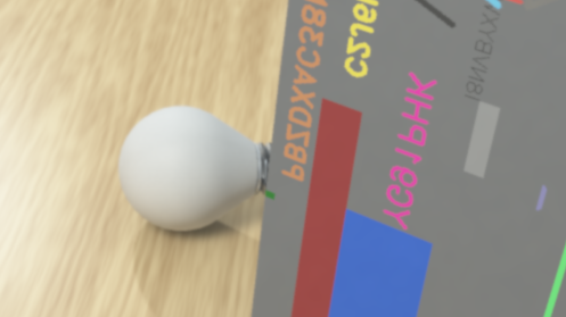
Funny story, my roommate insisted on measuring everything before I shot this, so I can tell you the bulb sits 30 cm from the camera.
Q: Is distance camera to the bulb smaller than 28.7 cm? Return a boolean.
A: false
